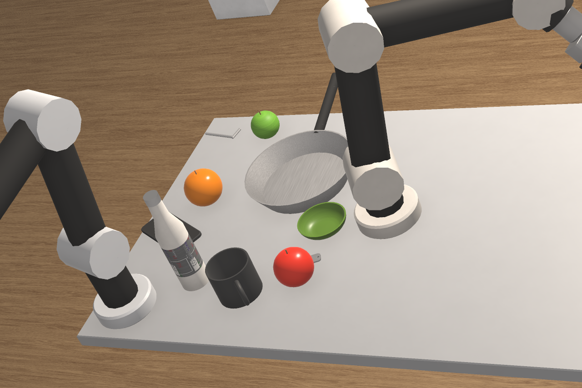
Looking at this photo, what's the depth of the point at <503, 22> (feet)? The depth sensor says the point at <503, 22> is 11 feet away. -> 11 feet
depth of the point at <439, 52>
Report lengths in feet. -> 11 feet
